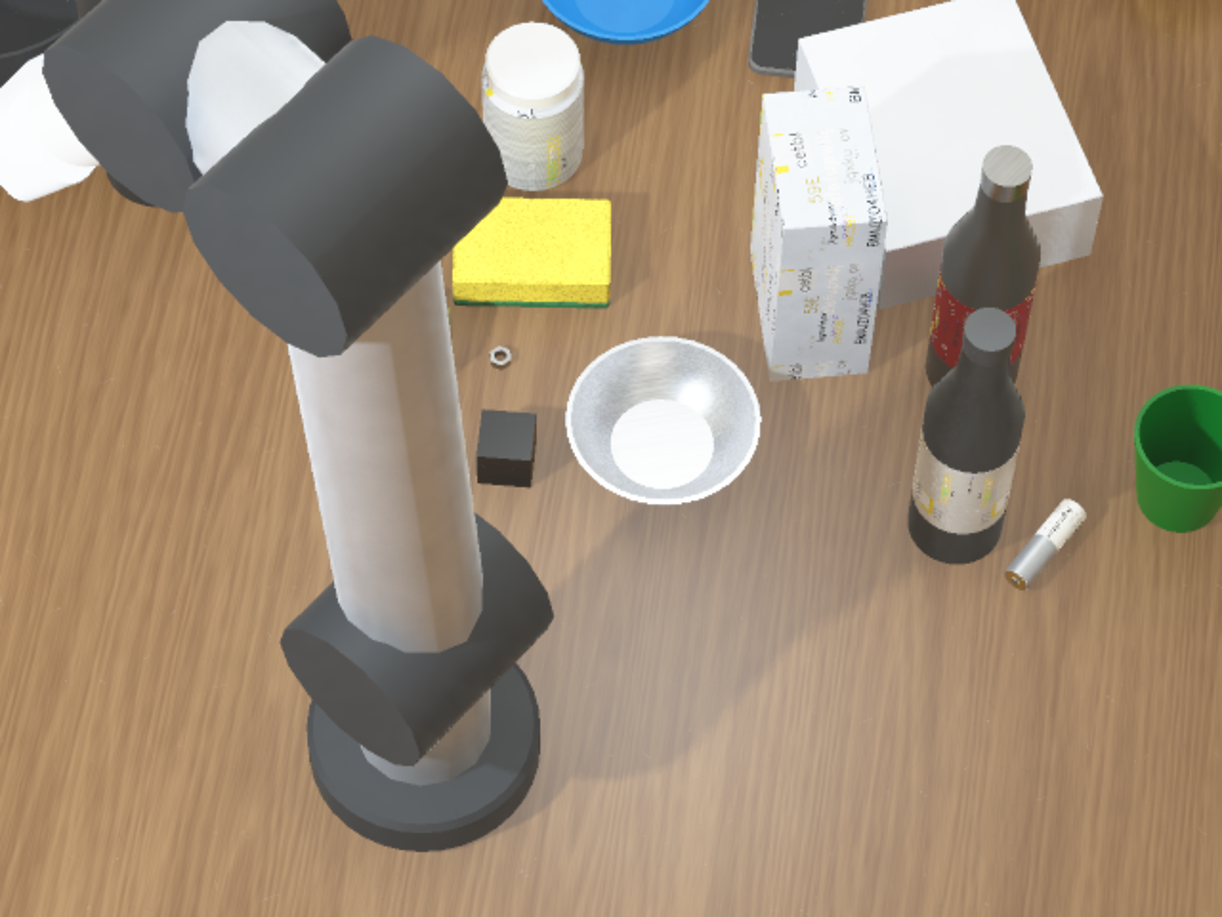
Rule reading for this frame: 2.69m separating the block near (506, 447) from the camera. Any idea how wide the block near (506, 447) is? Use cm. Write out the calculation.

Distance: about 269.0 cm (as stated)
Endpoints: (479, 446), (534, 450)
Size in the image = sqrt((534 - 479)^2 + (450 - 446)^2) = 55 px
Focal length: about 3910 px
Actual size = distance * size in the image / focal length = 269.0 * 55 / 3910 = 3.8 cm
